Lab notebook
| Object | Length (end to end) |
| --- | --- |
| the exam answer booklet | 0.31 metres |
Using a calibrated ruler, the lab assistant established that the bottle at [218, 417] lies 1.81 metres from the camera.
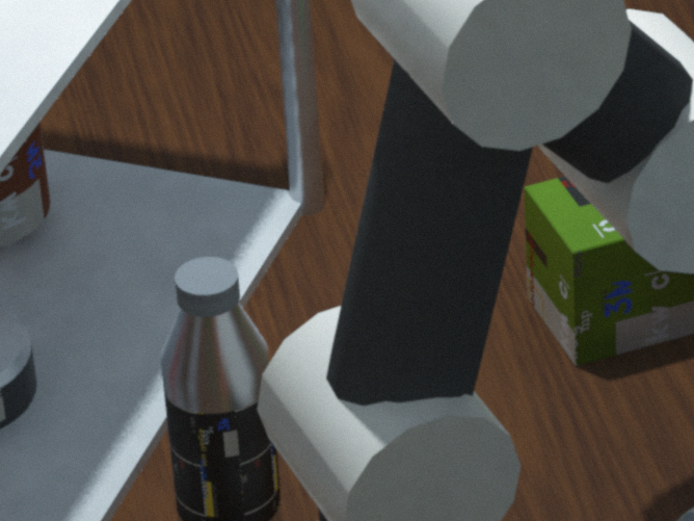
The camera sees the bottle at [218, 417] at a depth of 1.81 metres.
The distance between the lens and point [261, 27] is 2.3 metres.
